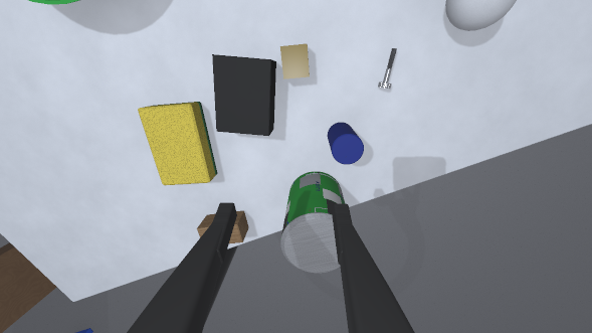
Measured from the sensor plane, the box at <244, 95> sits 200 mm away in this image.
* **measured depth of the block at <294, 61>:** 199 mm
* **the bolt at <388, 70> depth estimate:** 207 mm
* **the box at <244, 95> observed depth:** 200 mm
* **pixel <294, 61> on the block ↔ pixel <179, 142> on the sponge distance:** 134 mm
